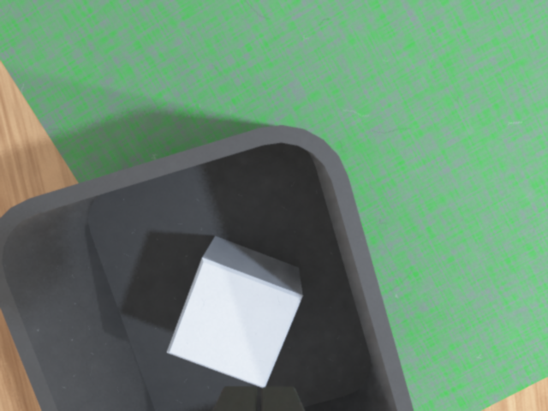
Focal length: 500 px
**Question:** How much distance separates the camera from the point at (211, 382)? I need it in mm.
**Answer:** 255 mm

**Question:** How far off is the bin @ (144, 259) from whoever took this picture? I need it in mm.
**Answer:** 245 mm

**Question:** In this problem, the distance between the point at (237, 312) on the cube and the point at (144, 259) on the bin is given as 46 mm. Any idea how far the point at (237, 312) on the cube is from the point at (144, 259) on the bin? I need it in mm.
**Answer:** 46 mm

